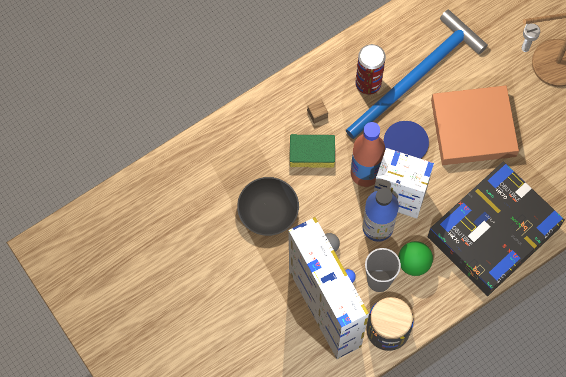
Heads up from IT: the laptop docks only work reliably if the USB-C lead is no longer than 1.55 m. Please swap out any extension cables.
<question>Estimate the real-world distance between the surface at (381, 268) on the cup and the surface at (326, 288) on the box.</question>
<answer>approximately 0.3 m</answer>
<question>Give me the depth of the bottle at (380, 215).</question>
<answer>approximately 2.45 m</answer>
